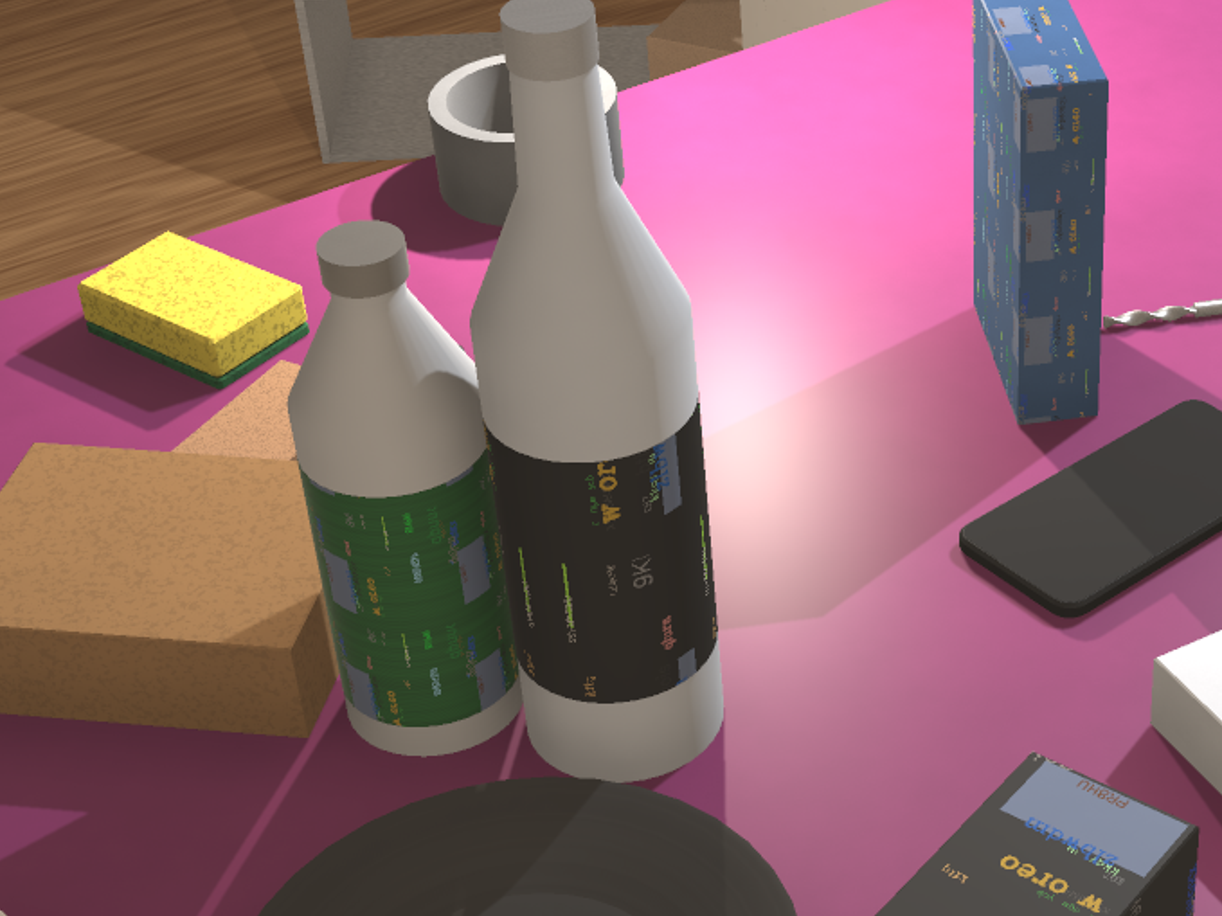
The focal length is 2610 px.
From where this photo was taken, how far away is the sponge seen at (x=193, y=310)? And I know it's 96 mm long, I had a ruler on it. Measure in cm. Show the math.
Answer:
Physical size ≈ 9.6 cm (given)
Edge pixels: (99, 271), (285, 348)
Size in the image = √((285 − 99)² + (348 − 271)²) = 201 px
Distance = focal length × physical size / size in the image = 2610 × 9.6 / 201 = 124.7 cm
